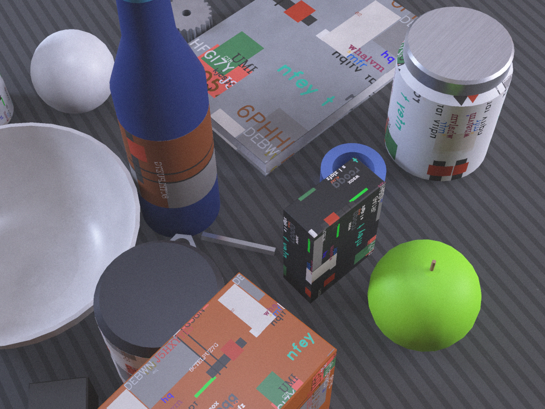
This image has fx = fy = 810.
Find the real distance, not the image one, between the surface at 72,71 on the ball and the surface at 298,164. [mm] 188
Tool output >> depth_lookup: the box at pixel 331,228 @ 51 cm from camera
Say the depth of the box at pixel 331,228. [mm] 510
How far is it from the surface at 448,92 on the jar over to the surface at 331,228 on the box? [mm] 127
